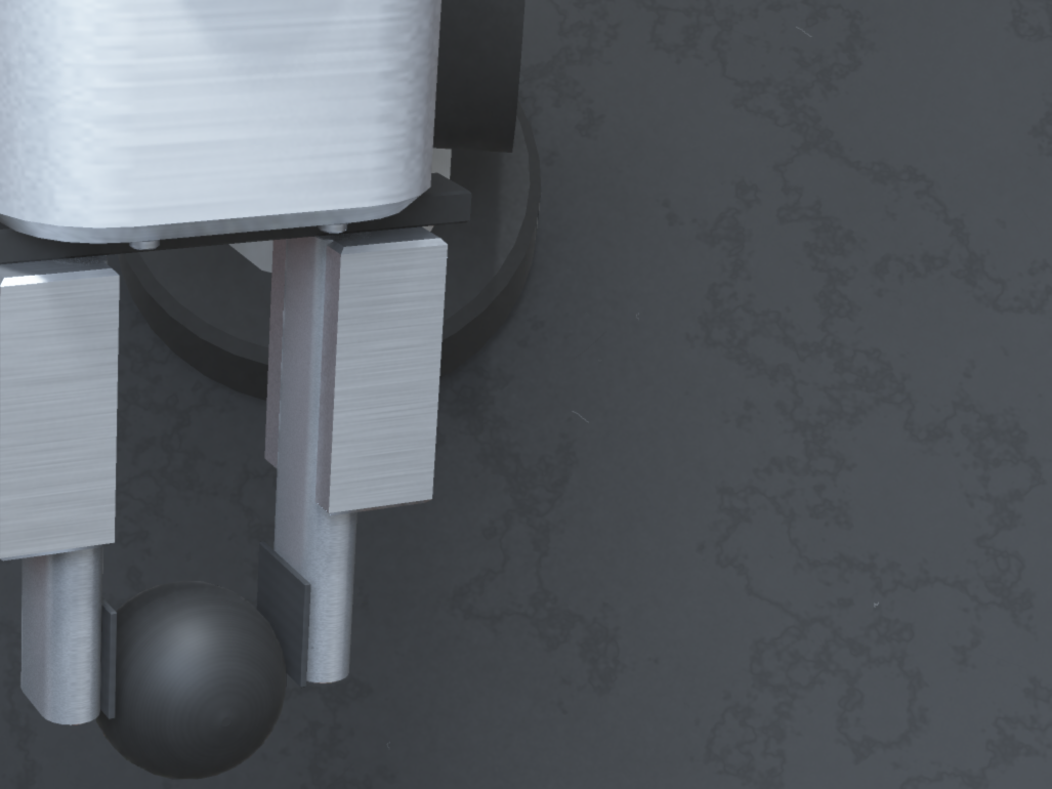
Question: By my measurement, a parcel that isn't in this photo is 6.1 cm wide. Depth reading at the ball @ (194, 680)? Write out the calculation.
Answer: Actual size ~ 3.1 cm
Opposite edges: (116, 666), (284, 698)
Size in the image = sqrt((284 - 116)**2 + (698 - 666)**2) = 171 px
Focal length ~ 2810 px
Depth = focal length * actual size / size in the image = 2810 * 3.1 / 171 = 50.9 cm
